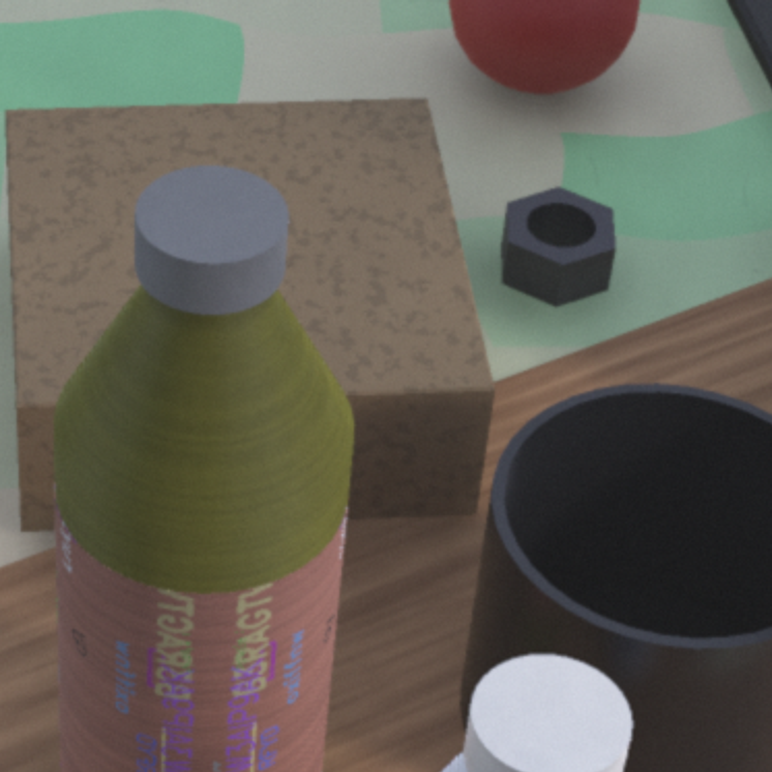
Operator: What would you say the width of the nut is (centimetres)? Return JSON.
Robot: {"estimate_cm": 3.4}
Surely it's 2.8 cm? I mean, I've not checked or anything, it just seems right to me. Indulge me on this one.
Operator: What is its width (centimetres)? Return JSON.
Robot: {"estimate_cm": 3.4}
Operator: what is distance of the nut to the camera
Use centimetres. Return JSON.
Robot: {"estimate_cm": 75.3}
